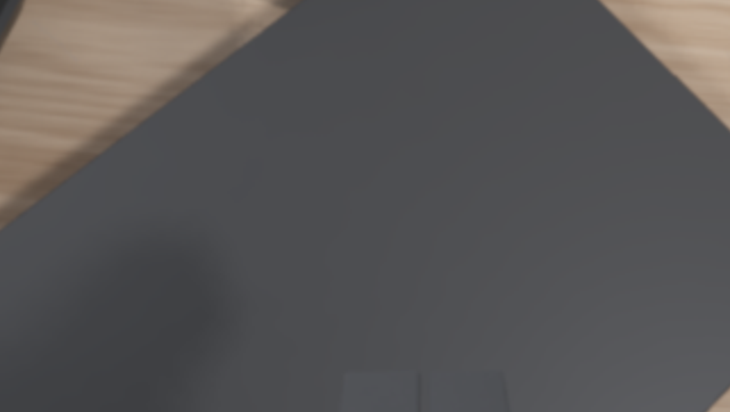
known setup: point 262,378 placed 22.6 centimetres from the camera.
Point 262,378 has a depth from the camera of 22.6 centimetres.
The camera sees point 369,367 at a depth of 22.6 centimetres.
